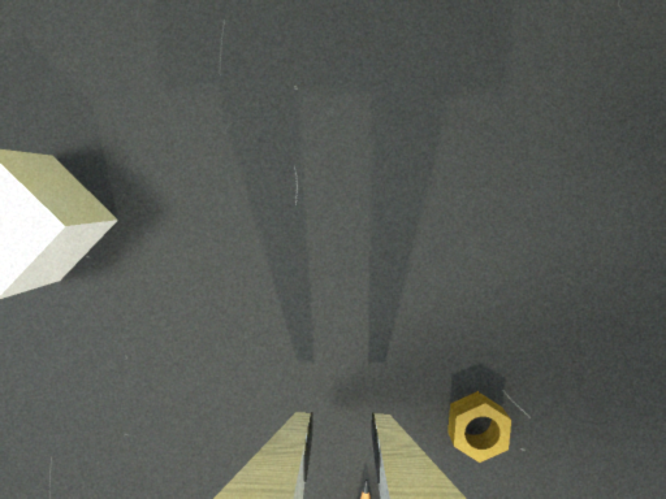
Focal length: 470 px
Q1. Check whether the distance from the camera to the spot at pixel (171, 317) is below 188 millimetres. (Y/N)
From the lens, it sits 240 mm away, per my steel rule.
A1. N

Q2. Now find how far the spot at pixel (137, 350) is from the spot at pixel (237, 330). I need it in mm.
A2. 54

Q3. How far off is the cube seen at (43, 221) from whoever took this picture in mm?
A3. 190

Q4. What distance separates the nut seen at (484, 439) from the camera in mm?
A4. 236

